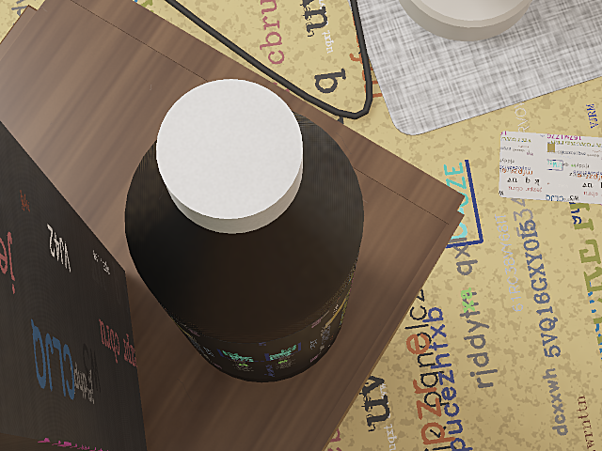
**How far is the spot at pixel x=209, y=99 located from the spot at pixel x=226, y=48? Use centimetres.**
66.2 centimeters

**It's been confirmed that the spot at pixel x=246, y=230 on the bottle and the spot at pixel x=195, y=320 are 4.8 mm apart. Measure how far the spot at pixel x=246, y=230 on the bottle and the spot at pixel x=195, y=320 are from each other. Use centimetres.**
About 4.8 centimeters, going by the photo. Is 4.8 mm a typo?

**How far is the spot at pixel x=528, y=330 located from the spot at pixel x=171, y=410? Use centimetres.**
48 centimeters

